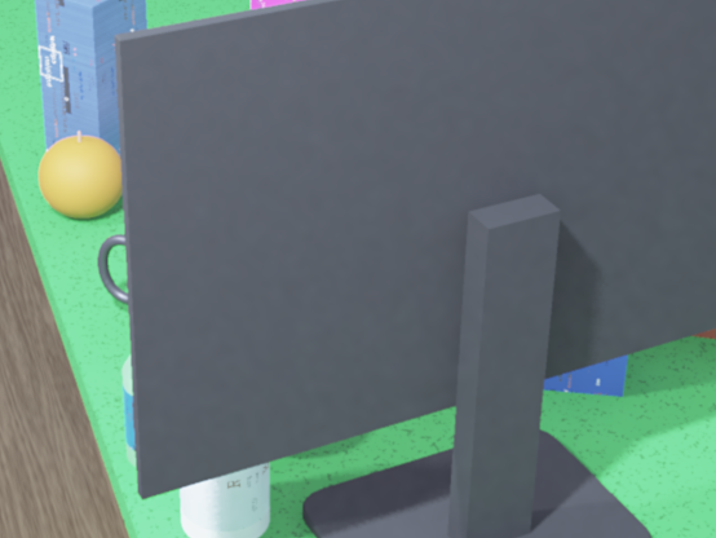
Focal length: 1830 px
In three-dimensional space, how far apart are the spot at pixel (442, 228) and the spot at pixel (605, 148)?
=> about 0.127 m
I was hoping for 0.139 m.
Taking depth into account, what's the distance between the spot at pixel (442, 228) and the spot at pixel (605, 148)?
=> about 0.127 m
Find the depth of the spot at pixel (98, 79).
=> about 1.712 m
